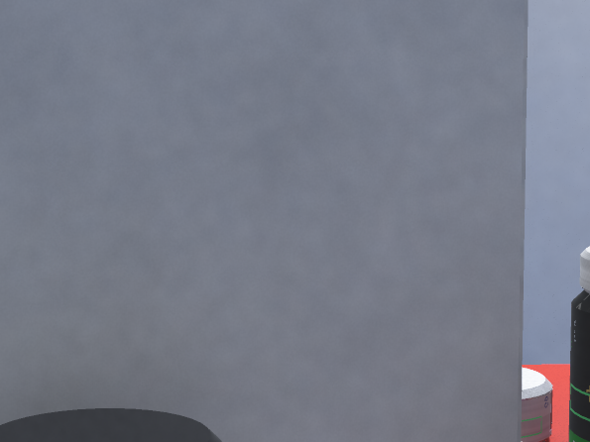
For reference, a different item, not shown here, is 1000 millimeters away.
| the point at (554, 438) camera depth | 818 millimeters |
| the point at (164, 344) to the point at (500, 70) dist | 148 millimeters |
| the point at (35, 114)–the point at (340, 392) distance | 140 millimeters |
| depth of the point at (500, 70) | 488 millimeters |
